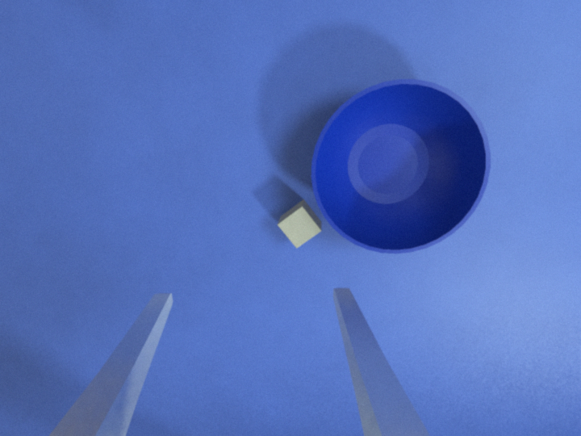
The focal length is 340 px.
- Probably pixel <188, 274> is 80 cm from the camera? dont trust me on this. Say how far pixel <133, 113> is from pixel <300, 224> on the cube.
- 17 cm
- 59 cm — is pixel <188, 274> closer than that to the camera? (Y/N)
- Y
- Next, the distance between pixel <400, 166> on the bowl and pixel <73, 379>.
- 40.7 cm
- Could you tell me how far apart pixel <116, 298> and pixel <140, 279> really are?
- 3.5 cm
